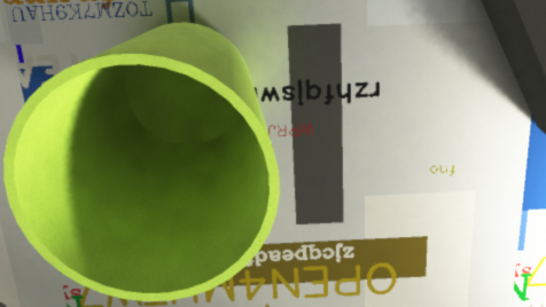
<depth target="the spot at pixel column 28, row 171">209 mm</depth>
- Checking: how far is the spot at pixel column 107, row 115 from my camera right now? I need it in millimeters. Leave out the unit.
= 272
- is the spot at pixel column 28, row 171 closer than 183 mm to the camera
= no
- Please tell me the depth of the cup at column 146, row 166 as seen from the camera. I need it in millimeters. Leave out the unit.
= 278
